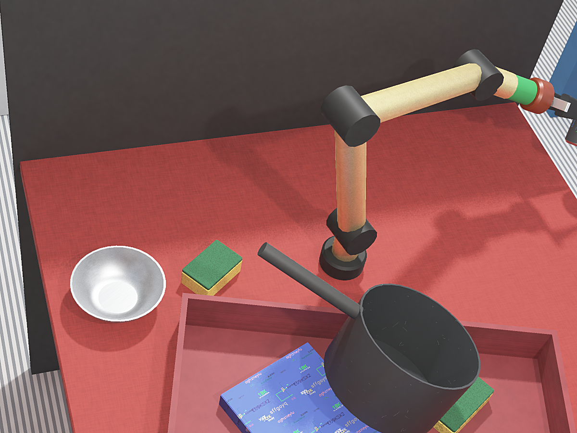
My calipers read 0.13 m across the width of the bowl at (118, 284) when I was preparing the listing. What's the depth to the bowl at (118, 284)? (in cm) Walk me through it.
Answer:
Physical size ≈ 13.0 cm (from the question)
Edges: (70, 284), (165, 284)
Size in pixels = 165 − 70 = 95 px
Focal length ≈ 1010 px
Distance from the camera = focal length × physical size ÷ size in pixels = 1010 × 13.0 ÷ 95 = 138.2 cm
